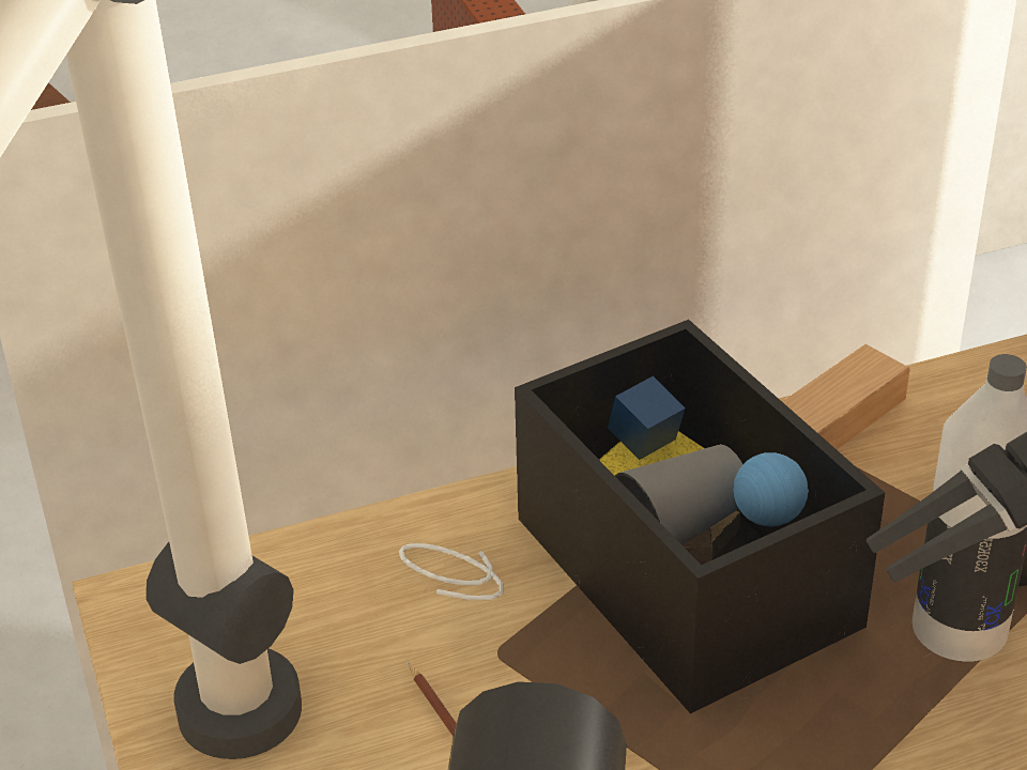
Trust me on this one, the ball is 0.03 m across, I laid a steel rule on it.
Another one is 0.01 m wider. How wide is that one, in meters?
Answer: 0.04 m.
